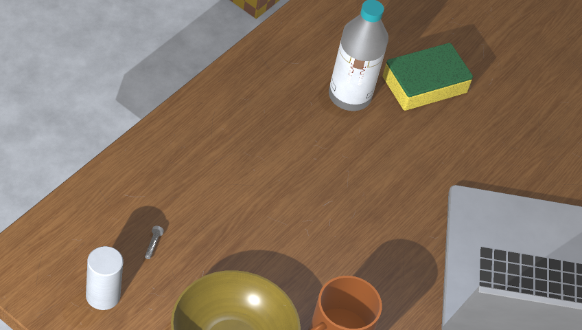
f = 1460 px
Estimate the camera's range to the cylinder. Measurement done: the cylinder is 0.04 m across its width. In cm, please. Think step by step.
Physical size ≈ 4.0 cm (from the question)
Opposite edges: (86, 277), (121, 278)
Size in pixels = √((121 - 86)² + (278 - 277)²) = 35 px
Depth = focal length · physical size / size in pixels = 1460 · 4.0 / 35 = 166.9 cm
